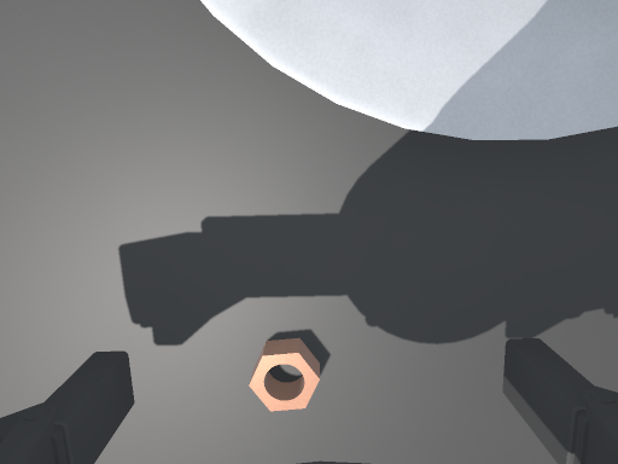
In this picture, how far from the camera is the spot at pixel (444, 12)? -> approx. 11.2 centimetres
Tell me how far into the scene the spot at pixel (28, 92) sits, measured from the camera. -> approx. 12.7 centimetres
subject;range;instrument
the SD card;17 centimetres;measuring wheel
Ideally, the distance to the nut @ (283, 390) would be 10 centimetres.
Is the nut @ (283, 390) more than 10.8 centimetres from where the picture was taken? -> yes
